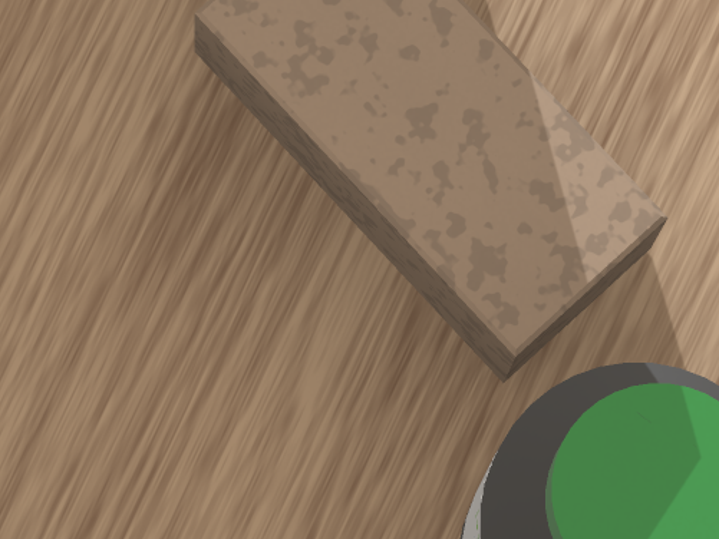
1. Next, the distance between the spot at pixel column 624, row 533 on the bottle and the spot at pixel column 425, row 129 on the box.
0.11 metres
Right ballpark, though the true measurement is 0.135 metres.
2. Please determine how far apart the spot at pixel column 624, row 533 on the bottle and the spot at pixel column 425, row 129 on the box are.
0.135 metres
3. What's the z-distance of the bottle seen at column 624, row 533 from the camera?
0.902 metres
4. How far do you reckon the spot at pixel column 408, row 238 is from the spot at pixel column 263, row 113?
0.048 metres
